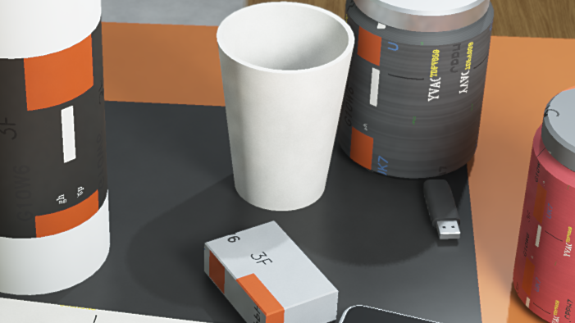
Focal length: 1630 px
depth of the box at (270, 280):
35 inches
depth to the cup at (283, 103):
37 inches
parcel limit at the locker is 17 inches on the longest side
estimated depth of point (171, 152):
41 inches
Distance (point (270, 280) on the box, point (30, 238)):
5 inches
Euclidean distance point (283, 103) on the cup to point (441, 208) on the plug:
5 inches
